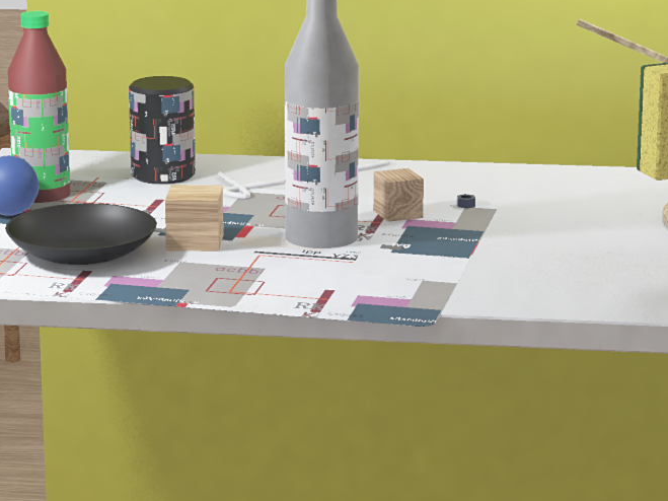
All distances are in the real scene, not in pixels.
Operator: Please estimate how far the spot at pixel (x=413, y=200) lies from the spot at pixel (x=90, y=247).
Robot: 1.2 ft
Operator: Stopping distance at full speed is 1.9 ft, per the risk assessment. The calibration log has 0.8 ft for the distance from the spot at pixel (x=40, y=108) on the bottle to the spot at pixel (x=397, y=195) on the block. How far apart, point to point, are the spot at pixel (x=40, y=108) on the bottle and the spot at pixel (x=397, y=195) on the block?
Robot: 0.8 ft
